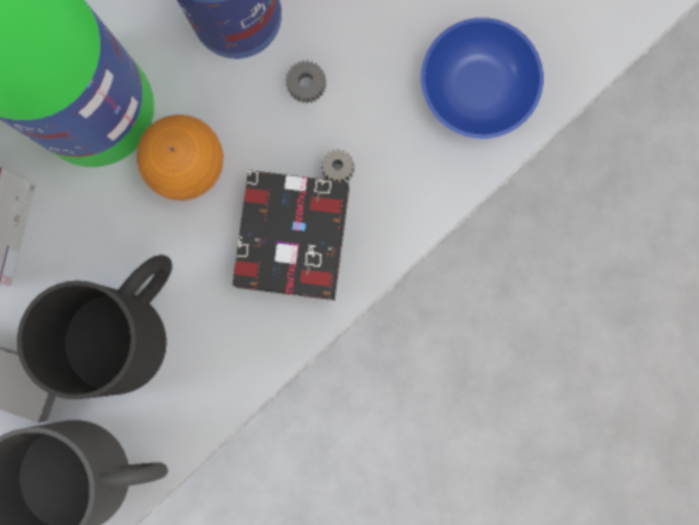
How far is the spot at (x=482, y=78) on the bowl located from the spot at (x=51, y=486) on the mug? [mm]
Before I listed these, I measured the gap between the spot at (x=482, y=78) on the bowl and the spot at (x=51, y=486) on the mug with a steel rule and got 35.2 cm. 352 mm
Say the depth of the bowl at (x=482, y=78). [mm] about 672 mm
